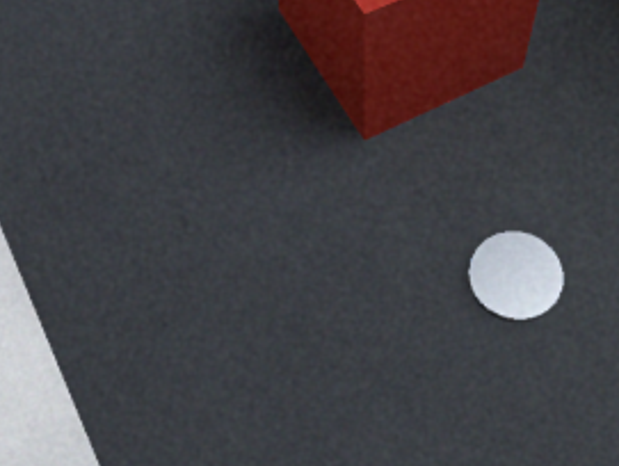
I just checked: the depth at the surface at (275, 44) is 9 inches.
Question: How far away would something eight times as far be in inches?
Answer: 72

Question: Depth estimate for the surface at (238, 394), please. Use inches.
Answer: 7.4

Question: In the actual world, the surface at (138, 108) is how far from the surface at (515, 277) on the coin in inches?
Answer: 3.8

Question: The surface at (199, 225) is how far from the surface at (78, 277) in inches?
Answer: 1

